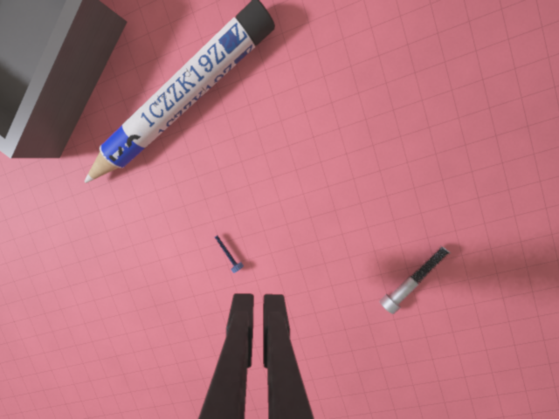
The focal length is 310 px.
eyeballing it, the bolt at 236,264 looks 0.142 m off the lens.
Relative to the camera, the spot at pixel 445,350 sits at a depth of 0.171 m.
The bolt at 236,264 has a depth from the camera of 0.169 m.
